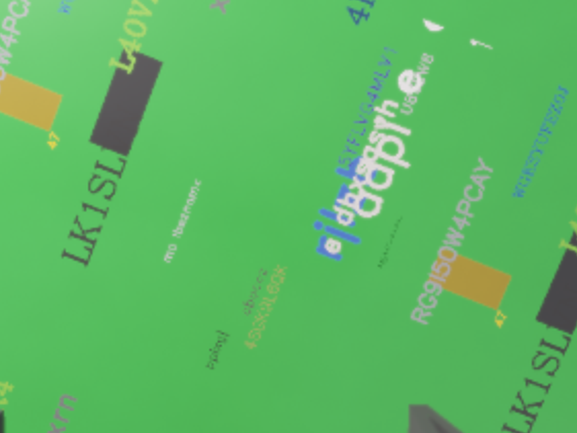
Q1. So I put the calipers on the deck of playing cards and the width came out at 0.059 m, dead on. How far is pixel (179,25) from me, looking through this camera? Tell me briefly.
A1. Maybe 0.197 m.

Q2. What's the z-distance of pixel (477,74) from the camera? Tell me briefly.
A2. The depth is 0.195 m.

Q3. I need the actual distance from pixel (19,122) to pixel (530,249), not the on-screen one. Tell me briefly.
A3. About 0.173 m.

